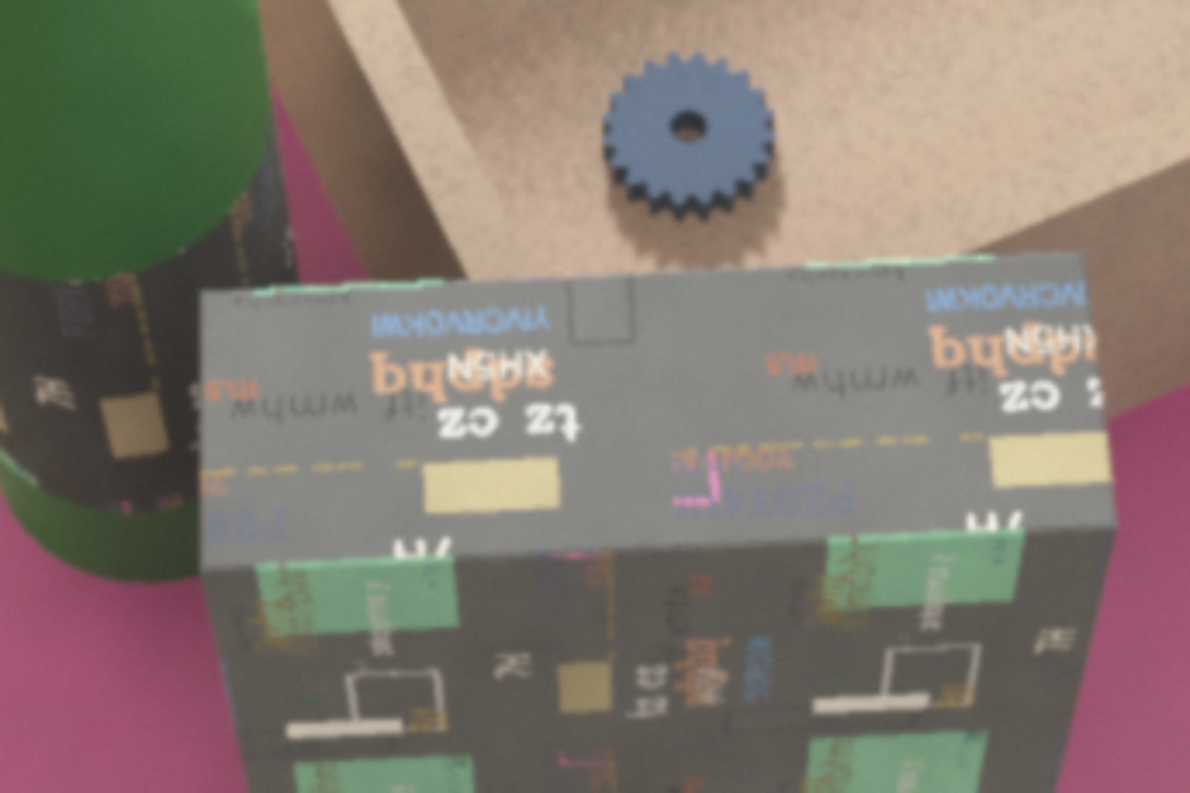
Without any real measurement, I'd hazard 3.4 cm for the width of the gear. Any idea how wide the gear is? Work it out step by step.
Depth ≈ 101.4 cm
Edge pixels: (603, 136), (773, 136)
Size in pixels = 773 − 603 = 170 px
Focal length ≈ 4270 px
True size = depth × size in pixels ÷ focal length = 101.4 × 170 ÷ 4270 = 4.0 cm
